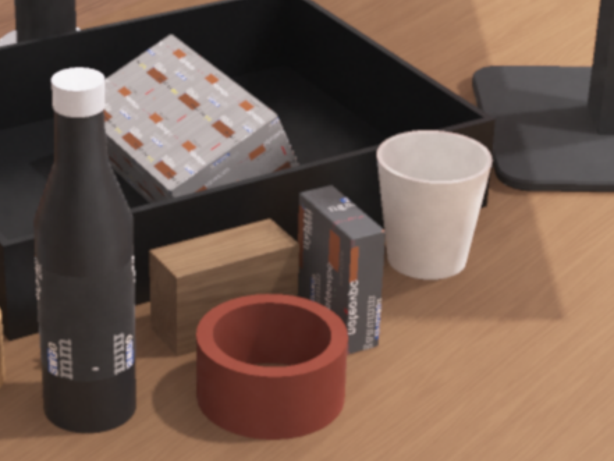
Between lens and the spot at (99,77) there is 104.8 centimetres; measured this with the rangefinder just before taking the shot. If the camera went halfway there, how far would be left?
52.4 centimetres
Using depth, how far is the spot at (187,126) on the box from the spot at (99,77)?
29.2 centimetres
